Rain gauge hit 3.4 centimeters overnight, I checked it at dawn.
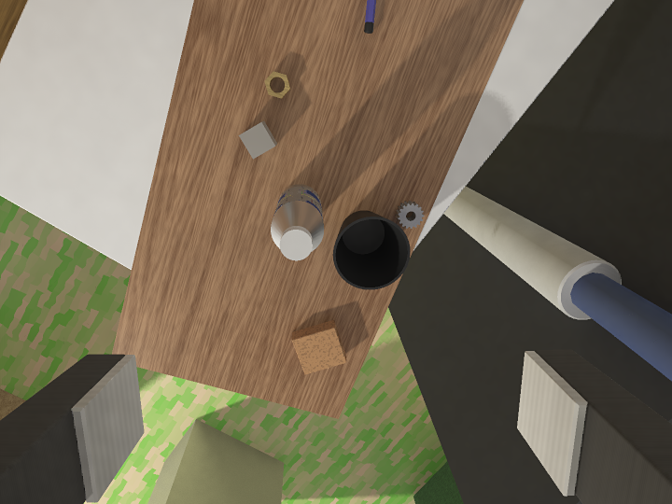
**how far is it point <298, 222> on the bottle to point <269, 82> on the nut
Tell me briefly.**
Straight line: 18.3 centimeters.

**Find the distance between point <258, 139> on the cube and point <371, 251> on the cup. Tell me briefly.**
20.2 centimeters

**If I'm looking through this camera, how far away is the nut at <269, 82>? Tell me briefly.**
Roughly 48.1 centimeters.

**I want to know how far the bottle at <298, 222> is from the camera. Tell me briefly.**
Maybe 40.8 centimeters.

